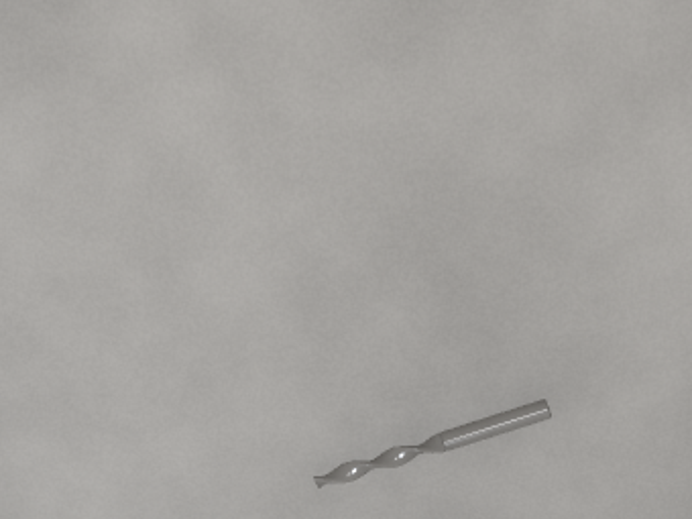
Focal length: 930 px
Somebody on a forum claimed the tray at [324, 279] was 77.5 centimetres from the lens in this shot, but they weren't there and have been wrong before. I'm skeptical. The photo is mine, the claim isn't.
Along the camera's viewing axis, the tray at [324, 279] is 19.5 centimetres out.
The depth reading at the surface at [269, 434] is 20.6 centimetres.
